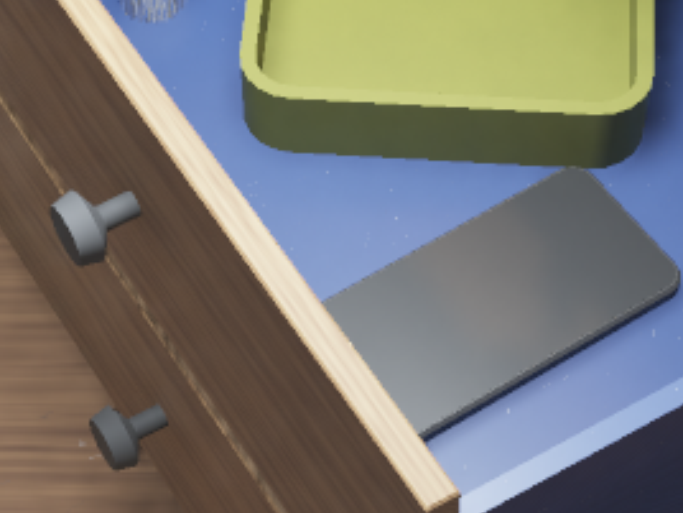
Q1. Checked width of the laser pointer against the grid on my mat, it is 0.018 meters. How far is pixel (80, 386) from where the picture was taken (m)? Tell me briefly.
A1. Pixel (80, 386) is at a depth of 1.011 meters.

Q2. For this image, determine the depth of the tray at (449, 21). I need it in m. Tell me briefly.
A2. The distance from the camera to the tray at (449, 21) is 0.926 meters.

